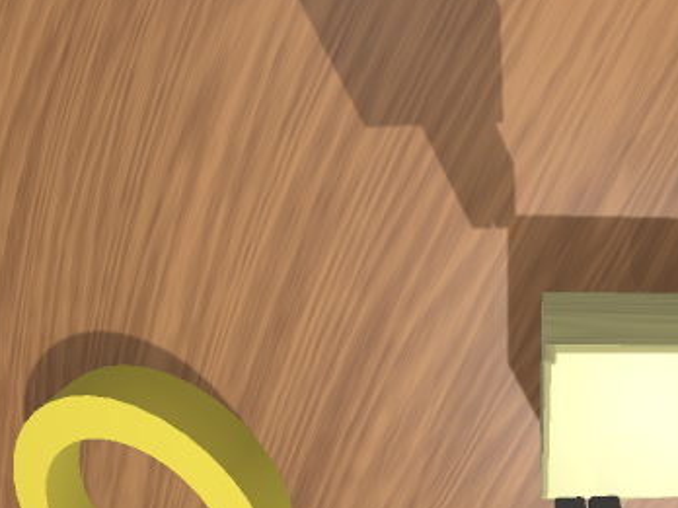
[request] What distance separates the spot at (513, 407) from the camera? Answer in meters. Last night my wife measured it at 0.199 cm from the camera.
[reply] 0.199 cm can't be right. It looks like about 0.199 meters.
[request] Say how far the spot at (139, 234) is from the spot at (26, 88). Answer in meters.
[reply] About 0.066 meters
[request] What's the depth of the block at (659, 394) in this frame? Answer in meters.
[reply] About 0.144 meters
